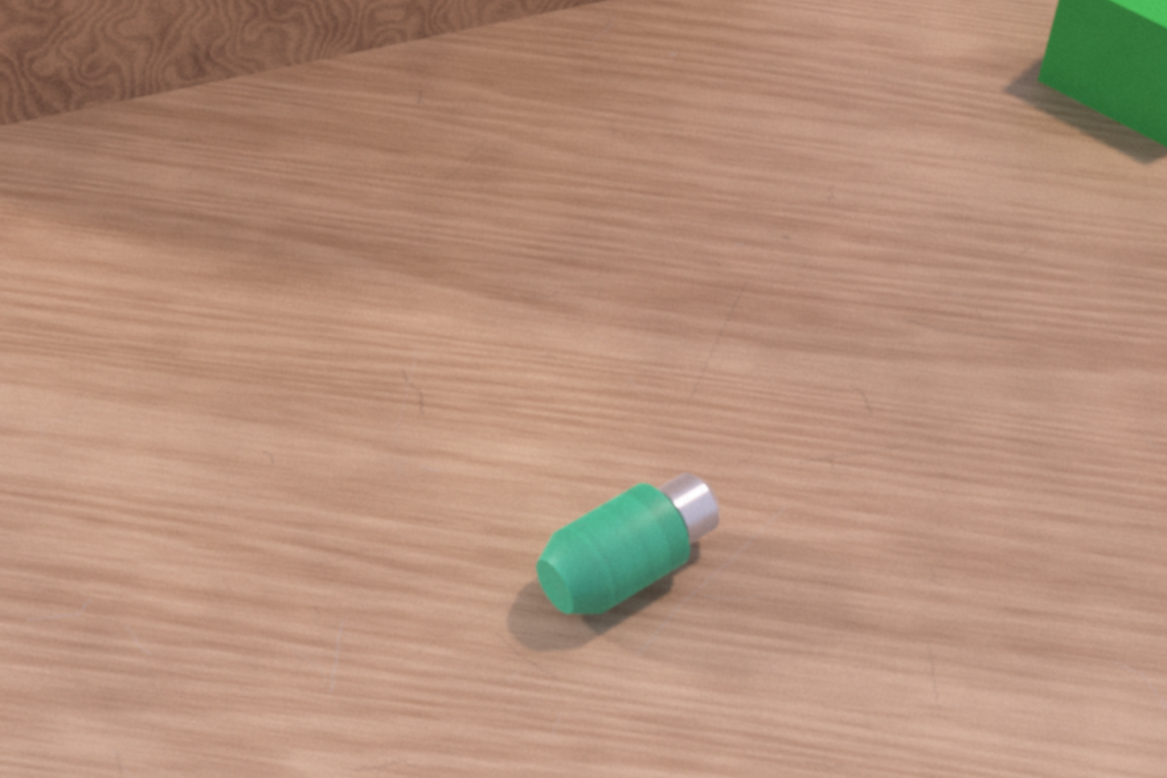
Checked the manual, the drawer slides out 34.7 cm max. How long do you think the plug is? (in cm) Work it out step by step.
Distance from the camera ≈ 44.0 cm
Edge pixels: (544, 592), (715, 493)
Apparent size = √((715 − 544)² + (592 − 493)²) = 198 px
Focal length ≈ 1860 px
True size = distance from the camera × apparent size / focal length = 44.0 × 198 / 1860 = 4.7 cm
